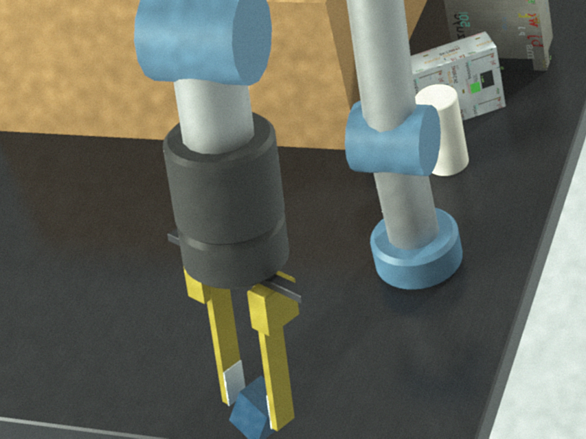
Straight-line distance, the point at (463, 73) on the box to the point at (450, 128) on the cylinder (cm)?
8 centimeters
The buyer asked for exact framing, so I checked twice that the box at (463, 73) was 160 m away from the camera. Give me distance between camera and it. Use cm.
Roughly 157.8 centimeters. The 160 m figure must have the wrong number or unit.
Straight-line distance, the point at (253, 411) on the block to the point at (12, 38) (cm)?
64 centimeters
